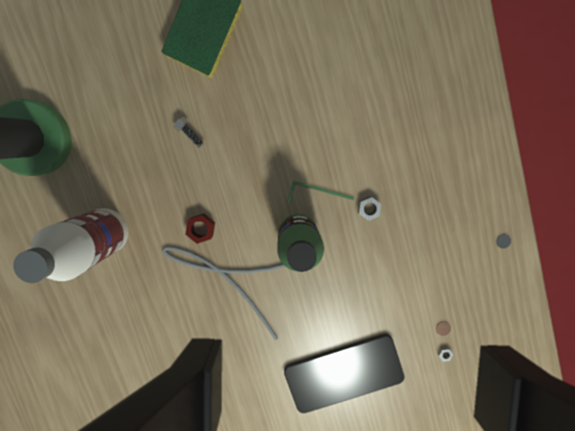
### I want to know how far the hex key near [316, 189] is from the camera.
Around 0.521 meters.

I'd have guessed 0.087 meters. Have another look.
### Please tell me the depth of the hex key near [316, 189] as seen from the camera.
Around 0.521 meters.

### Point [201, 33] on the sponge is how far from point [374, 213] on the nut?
Around 0.291 meters.

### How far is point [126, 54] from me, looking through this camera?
Around 0.497 meters.

